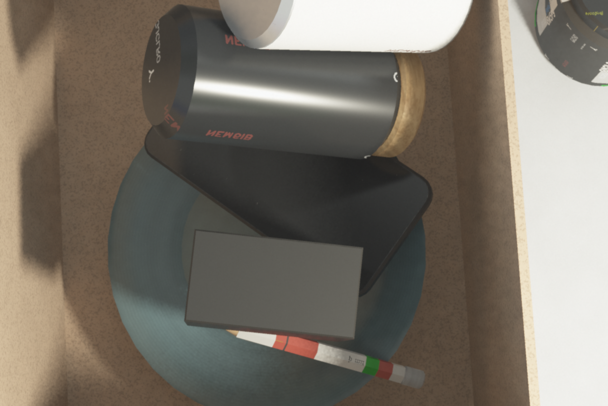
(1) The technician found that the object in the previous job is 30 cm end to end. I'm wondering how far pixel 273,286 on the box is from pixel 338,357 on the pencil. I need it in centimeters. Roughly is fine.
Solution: 11 cm
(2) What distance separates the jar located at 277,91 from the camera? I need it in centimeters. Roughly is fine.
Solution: 67 cm
